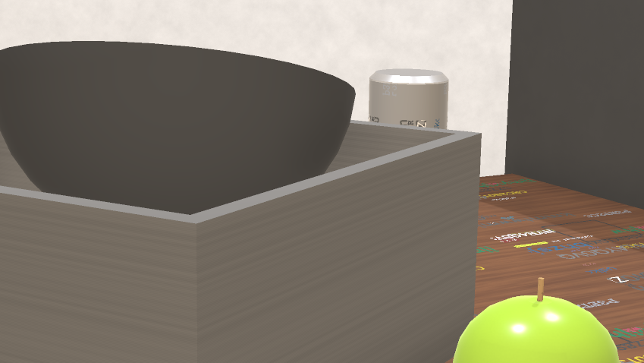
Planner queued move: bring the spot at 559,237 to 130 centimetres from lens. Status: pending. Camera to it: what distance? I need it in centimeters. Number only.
95.6
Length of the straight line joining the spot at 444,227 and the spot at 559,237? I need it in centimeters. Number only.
32.8
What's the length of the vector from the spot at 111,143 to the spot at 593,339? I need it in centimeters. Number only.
23.2
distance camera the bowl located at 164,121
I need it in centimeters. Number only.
56.7
